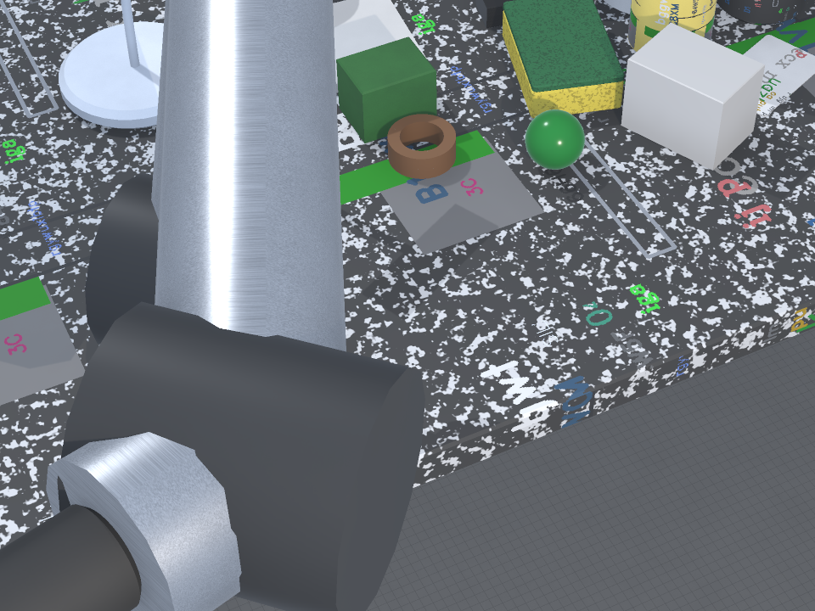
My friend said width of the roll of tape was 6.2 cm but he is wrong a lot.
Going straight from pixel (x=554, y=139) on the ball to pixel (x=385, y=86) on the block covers 12.9 cm.
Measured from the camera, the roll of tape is 116.4 cm away.
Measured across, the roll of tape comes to 4.8 cm.
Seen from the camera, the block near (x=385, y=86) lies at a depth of 117.4 cm.
